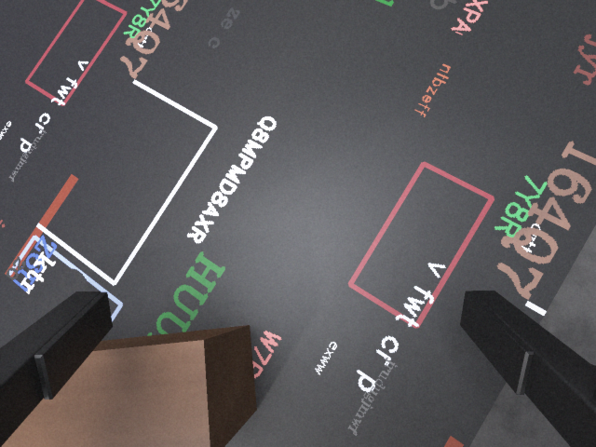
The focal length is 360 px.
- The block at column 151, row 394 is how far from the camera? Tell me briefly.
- Close to 9.8 centimeters.
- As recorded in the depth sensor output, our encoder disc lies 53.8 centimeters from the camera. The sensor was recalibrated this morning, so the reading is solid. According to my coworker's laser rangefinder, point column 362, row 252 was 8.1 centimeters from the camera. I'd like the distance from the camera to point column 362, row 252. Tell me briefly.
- 8.1 centimeters from the camera.
